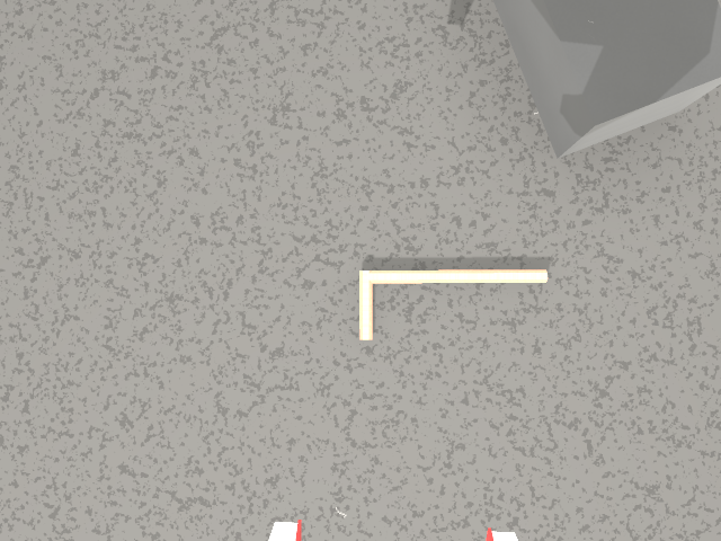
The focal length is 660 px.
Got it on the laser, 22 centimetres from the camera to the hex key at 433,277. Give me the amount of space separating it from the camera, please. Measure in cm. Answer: It's 22 centimetres away.
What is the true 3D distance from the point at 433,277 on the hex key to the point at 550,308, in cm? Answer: I get 4.1 centimetres.
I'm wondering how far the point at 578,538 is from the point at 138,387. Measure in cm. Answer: 15.6 centimetres
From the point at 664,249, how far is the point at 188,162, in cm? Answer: Straight line: 16.4 centimetres.
